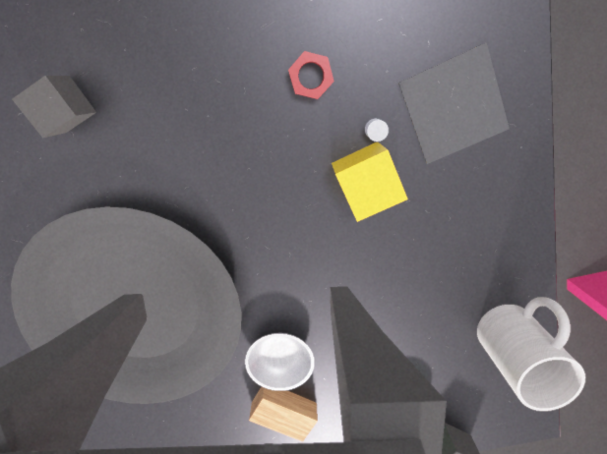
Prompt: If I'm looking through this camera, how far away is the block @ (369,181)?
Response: 15 inches

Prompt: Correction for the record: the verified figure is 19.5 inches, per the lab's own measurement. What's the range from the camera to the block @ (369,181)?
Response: 19.5 inches

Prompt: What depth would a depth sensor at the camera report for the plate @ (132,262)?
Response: 23.6 inches

